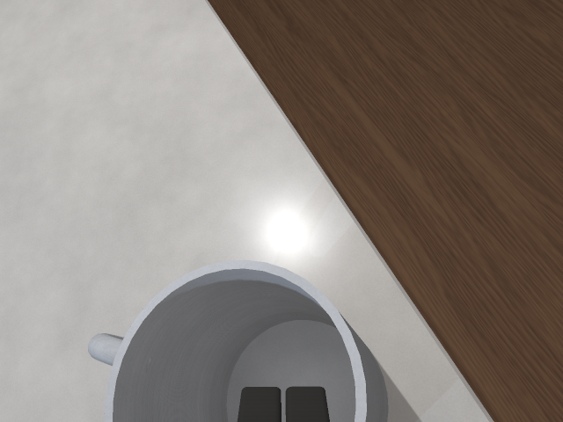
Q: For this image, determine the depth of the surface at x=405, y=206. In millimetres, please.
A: 1086 mm.
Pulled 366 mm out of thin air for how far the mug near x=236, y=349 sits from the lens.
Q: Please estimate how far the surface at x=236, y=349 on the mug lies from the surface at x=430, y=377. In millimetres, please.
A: 95 mm.
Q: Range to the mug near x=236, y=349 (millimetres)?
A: 236 mm.
